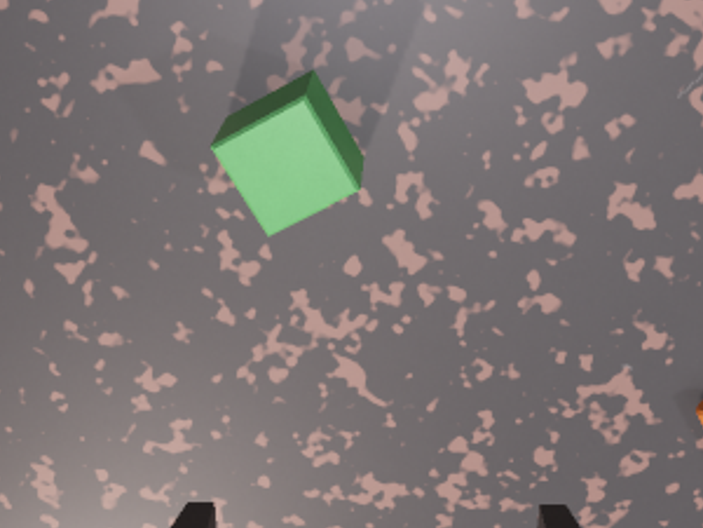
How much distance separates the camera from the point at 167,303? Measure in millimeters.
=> 283
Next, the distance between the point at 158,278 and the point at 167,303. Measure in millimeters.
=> 8
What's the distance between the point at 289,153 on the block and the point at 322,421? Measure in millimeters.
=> 95
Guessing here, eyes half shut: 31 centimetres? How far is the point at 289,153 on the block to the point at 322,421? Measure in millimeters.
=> 95
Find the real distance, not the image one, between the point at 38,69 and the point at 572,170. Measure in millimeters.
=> 138
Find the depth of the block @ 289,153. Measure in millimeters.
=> 236
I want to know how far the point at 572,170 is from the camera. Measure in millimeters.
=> 261
